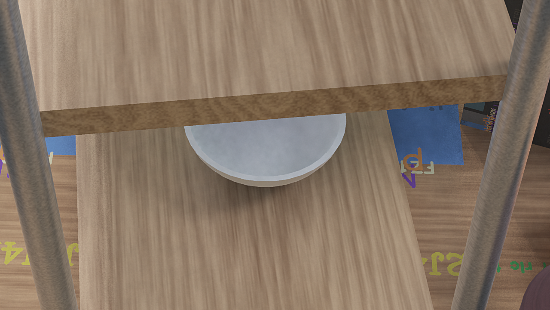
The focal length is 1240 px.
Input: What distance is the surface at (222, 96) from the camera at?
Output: 38.6 centimeters
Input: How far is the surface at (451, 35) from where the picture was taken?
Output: 40.5 centimeters
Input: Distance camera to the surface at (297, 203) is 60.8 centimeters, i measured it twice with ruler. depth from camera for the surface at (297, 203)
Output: 60.8 centimeters
